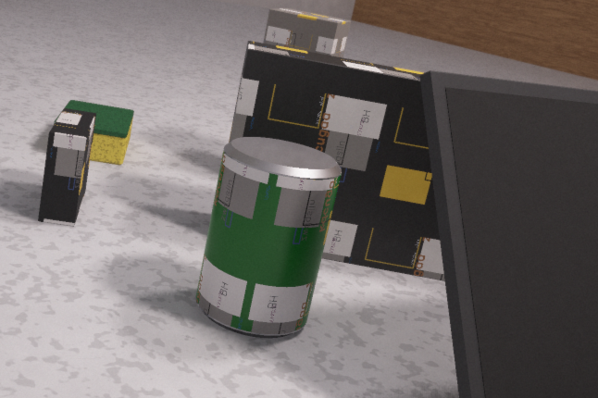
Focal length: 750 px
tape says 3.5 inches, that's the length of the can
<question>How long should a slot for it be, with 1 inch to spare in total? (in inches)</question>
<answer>4.5 inches</answer>
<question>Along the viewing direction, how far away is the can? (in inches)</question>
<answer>12.4 inches</answer>
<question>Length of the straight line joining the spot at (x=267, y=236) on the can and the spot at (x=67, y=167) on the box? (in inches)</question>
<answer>5.5 inches</answer>
